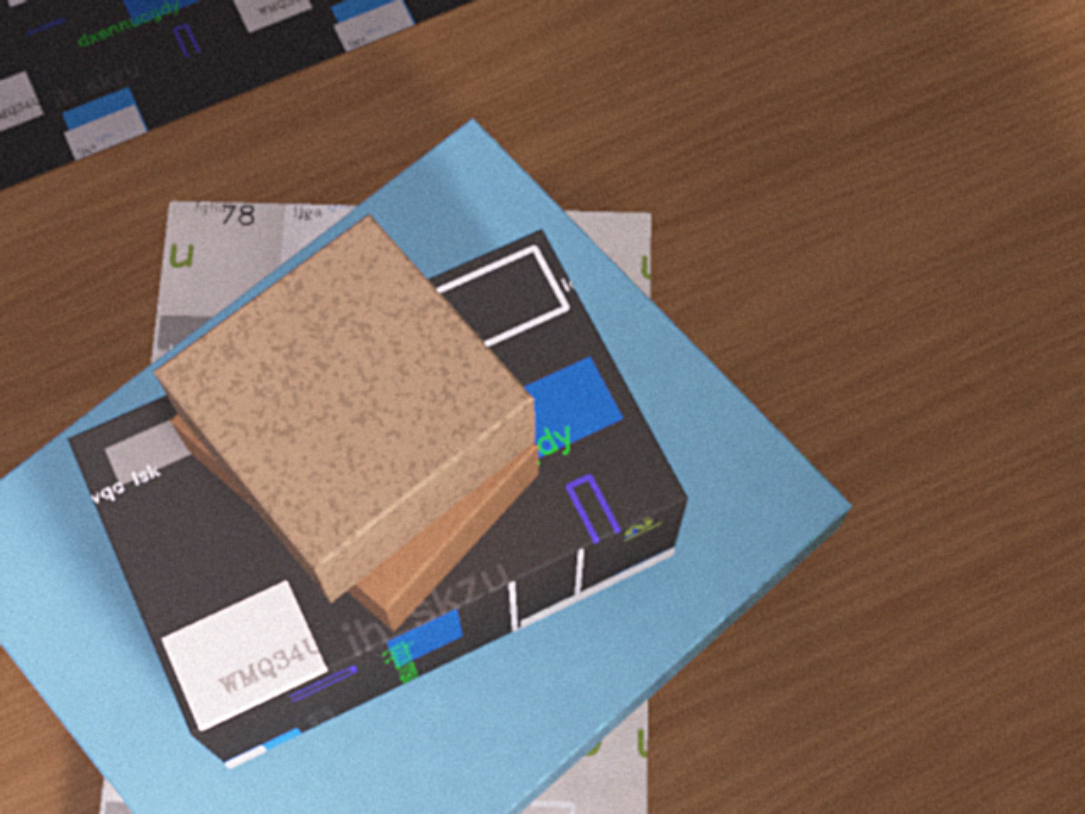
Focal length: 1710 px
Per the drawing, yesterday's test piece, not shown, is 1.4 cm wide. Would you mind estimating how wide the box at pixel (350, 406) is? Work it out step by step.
Depth: about 39.0 cm
Endpoints: (239, 489), (459, 315)
Apparent size = sqrt((459 - 239)^2 + (489 - 315)^2) = 280 px
Physical size = depth * apparent size / focal length = 39.0 * 280 / 1710 = 6.4 cm
